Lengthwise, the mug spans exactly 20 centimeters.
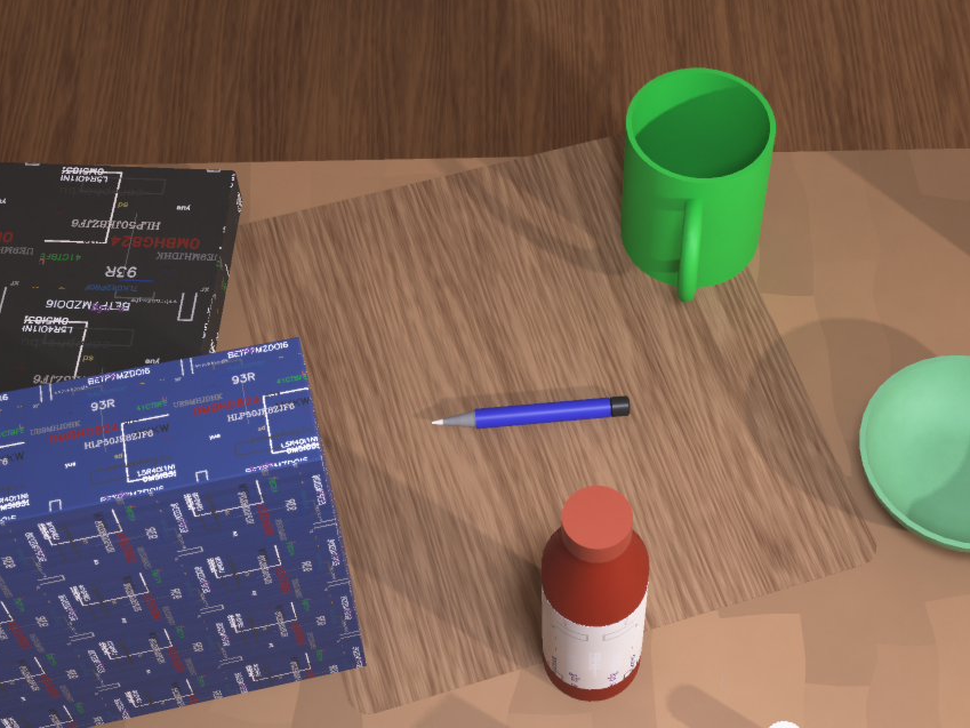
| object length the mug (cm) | 20 |
